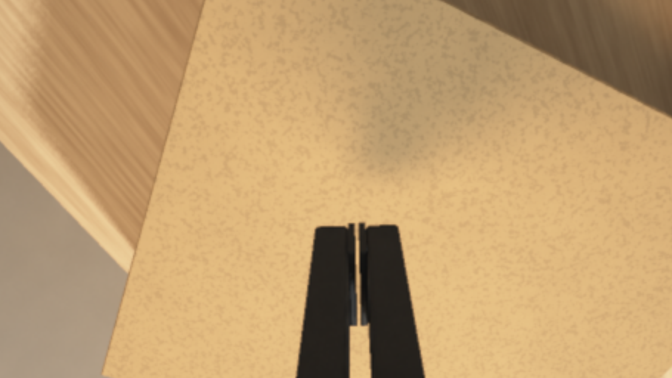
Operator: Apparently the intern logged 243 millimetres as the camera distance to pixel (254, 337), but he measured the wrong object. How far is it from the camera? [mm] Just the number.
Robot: 206
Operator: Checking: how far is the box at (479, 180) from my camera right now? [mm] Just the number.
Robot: 169
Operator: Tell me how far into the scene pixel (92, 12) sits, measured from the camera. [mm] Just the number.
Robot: 220
